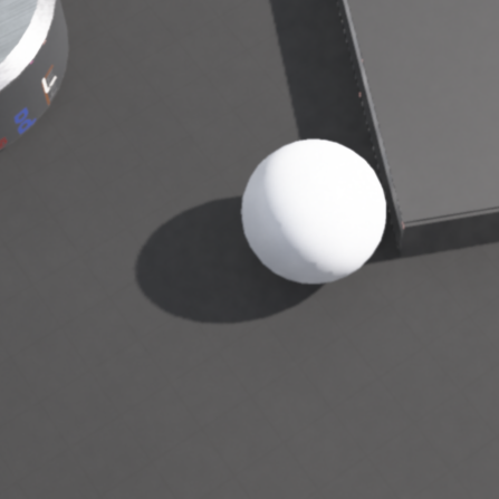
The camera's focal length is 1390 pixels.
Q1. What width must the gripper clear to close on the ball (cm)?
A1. 3.8 cm

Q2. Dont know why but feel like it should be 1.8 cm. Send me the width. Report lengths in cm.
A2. 3.8 cm

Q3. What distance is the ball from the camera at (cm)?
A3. 36.7 cm

